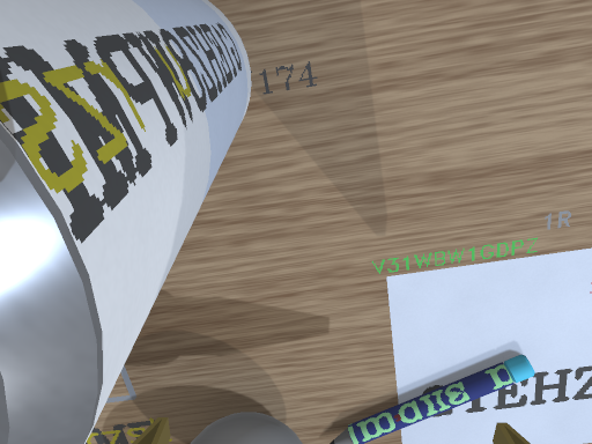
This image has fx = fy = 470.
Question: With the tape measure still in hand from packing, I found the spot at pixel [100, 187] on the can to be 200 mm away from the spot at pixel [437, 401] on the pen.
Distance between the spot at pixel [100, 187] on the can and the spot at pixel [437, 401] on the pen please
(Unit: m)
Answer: 0.2 m

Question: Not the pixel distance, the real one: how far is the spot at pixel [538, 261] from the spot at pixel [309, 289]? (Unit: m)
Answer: 0.091 m

